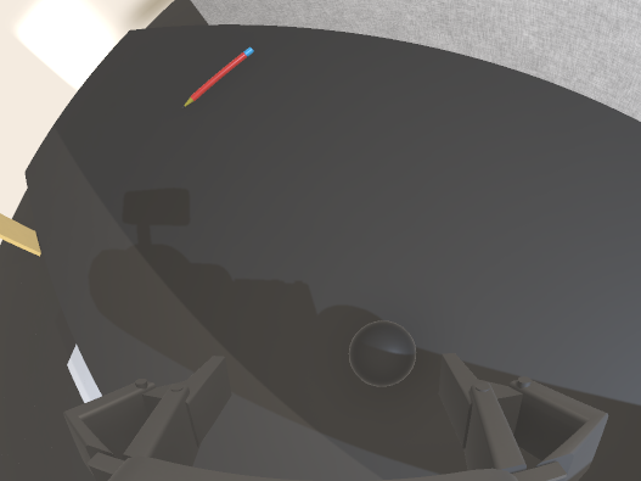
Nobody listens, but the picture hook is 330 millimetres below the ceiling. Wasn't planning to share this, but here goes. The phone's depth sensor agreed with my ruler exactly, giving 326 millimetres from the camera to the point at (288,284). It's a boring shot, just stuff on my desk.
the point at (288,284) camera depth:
326 millimetres
